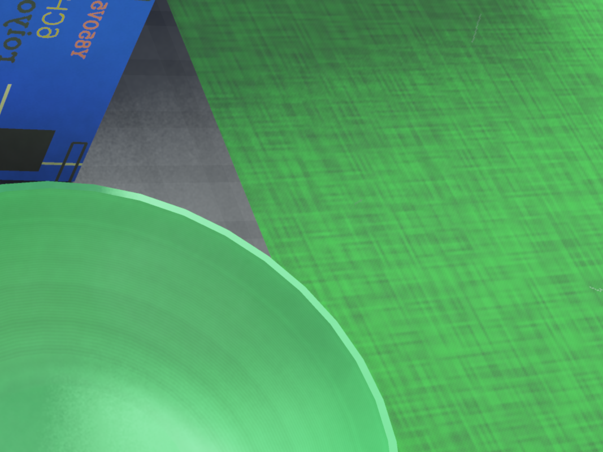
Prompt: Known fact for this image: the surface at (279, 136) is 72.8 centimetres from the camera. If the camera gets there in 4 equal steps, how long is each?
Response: That comes to 18.2 centimetres.

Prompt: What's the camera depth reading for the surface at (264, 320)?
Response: The camera sees the surface at (264, 320) at a depth of 61.8 centimetres.

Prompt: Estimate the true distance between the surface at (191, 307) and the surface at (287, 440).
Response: Measured in 3D, the distance from the surface at (191, 307) to the surface at (287, 440) is 5.6 centimetres.

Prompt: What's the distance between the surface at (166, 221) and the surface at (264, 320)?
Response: As the crow flies, the surface at (166, 221) to the surface at (264, 320) is 4.6 centimetres.

